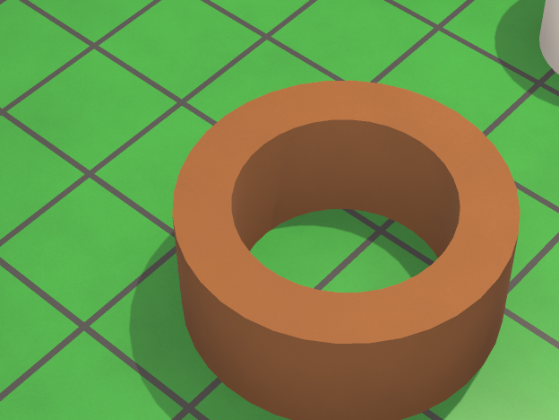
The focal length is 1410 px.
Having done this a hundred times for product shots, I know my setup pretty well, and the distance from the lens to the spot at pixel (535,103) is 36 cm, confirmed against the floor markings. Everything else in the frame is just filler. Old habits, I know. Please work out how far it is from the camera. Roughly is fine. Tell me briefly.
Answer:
The distance between the lens and the spot at pixel (535,103) is 36 cm.
